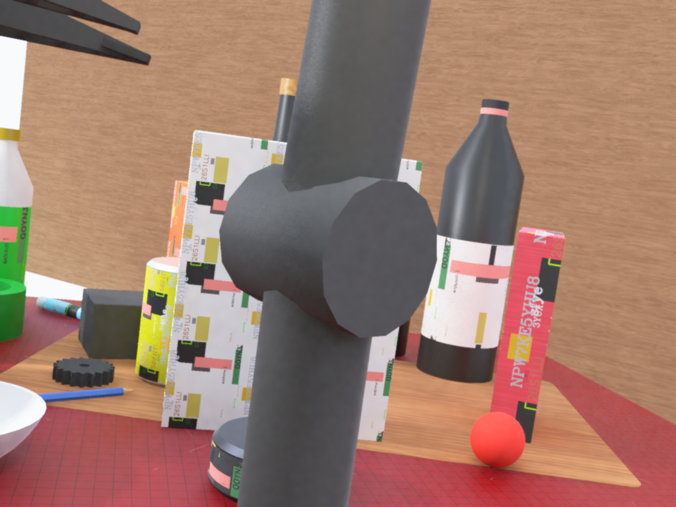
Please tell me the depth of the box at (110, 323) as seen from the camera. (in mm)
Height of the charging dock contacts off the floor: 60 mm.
783 mm.
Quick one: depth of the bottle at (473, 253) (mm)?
868 mm.
